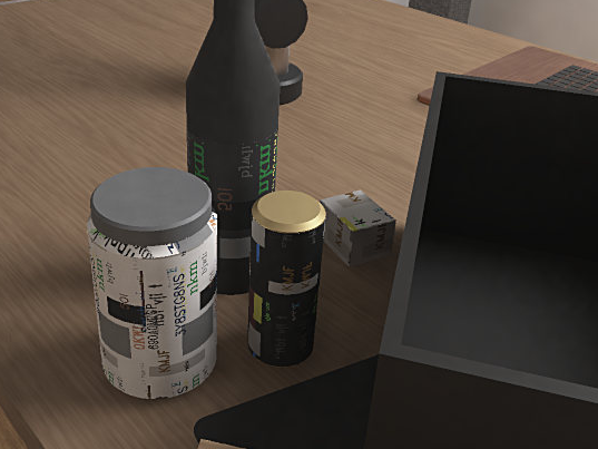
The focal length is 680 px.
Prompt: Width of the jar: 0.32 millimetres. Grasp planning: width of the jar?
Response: I think there's been a mix-up: it looks like 83 millimetres, not 0.32 millimetres.

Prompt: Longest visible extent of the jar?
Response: Around 166 millimetres

